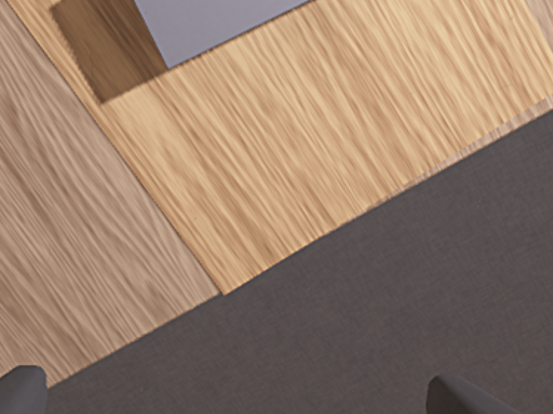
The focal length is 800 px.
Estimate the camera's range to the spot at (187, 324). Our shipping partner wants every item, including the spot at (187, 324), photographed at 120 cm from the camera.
about 123.6 cm
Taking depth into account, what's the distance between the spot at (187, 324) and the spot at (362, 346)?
about 27.9 cm
